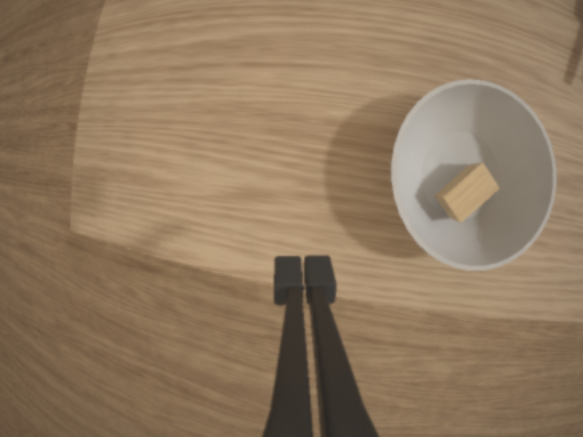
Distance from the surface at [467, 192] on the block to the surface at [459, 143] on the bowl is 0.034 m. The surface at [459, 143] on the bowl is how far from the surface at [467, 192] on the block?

0.034 m

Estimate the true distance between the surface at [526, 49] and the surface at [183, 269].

about 0.832 m

